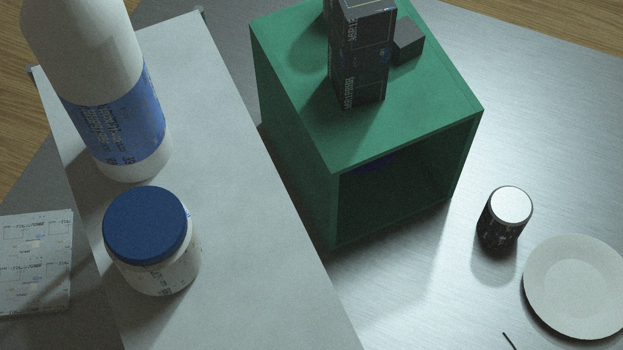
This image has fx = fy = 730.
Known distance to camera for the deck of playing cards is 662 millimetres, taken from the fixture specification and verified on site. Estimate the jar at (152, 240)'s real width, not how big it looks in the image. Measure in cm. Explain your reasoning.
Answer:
Distance ≈ 69.3 cm
Edge pixels: (110, 257), (194, 225)
Size in pixels = √((194 - 110)² + (257 - 225)²) = 90 px
True size = distance × size in pixels / focal length = 69.3 × 90 / 730 = 8.5 cm
